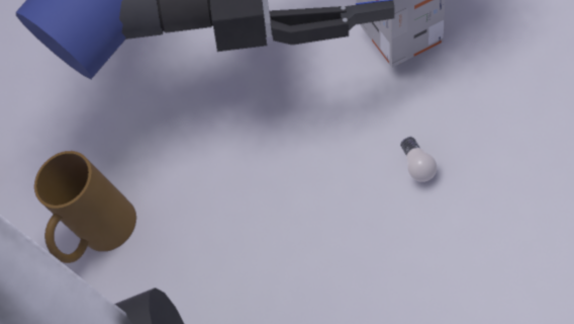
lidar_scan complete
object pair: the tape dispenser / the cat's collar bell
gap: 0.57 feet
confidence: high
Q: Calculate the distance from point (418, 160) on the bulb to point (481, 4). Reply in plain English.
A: Estimated: 0.7 feet.
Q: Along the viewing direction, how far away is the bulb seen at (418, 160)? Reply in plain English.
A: It's 5.4 feet away.
